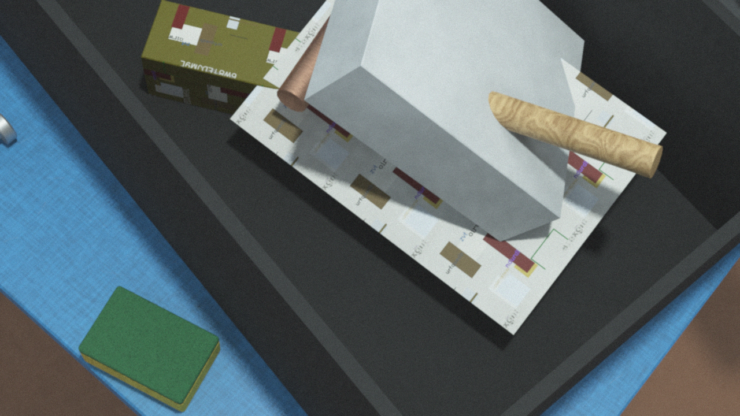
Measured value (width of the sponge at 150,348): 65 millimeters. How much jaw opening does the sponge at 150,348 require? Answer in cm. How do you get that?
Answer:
True size ≈ 6.5 cm (from the question)
So the width is 6.5 cm.
